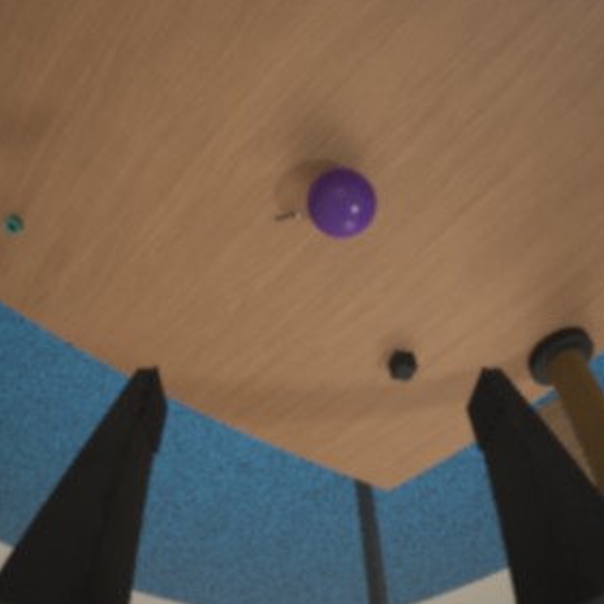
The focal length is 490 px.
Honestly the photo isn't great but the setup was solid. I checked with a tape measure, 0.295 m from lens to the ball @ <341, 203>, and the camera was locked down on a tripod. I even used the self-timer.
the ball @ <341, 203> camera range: 0.295 m
